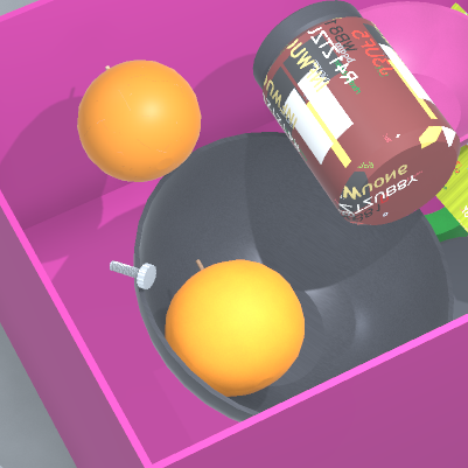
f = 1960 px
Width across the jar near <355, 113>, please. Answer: 0.077 metres
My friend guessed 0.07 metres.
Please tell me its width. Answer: 0.077 metres
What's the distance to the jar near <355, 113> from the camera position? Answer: 1.091 metres
